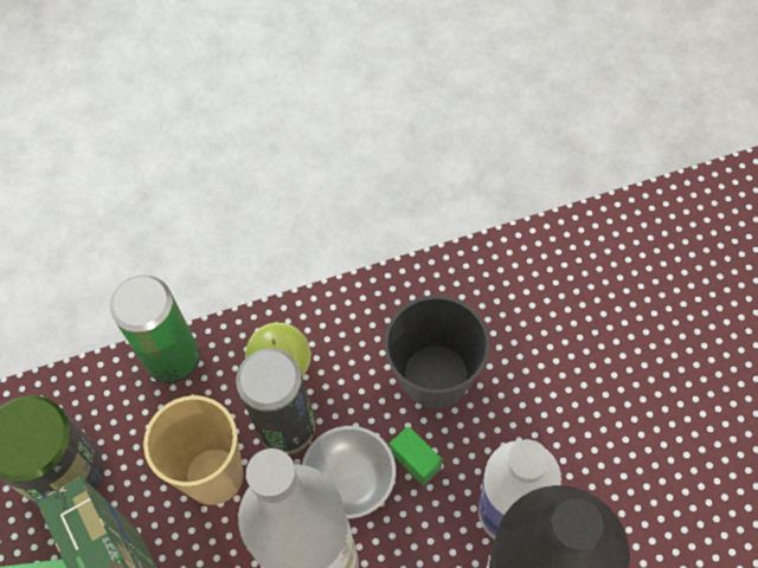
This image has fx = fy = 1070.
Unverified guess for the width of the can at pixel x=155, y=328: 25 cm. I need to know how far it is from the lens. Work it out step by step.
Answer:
Physical size: about 5.2 cm
Edges: (130, 346), (180, 314)
Apparent size = sqrt((180 - 130)^2 + (346 - 314)^2) = 59 px
Distance from the camera = focal length * physical size / apparent size = 1070 * 5.2 / 59 = 94.3 cm
